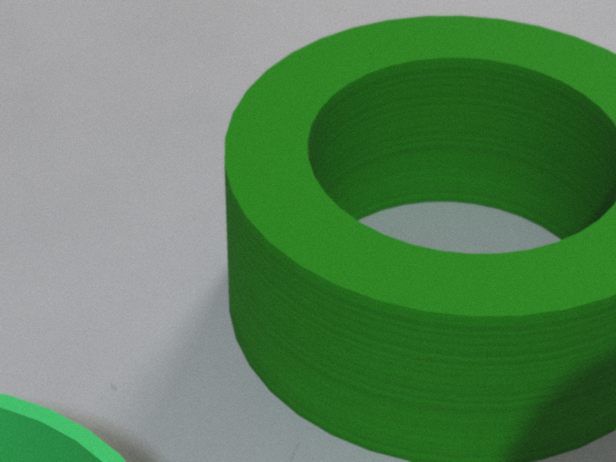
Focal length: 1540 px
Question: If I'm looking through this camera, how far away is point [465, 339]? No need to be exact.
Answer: 33cm.

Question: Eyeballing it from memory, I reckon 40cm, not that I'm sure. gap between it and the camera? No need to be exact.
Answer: 33cm.

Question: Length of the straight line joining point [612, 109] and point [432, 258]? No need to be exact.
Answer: 7cm.

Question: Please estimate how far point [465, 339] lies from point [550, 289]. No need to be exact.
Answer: 2cm.

